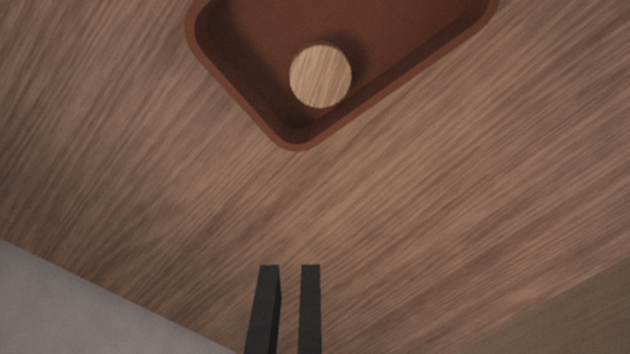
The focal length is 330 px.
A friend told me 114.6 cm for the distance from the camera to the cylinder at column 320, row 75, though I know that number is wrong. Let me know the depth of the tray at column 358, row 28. 31.4 cm or so.
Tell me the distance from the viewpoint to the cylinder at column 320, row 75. Around 30.9 cm.
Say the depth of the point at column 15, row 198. The point at column 15, row 198 sits about 40.1 cm away.
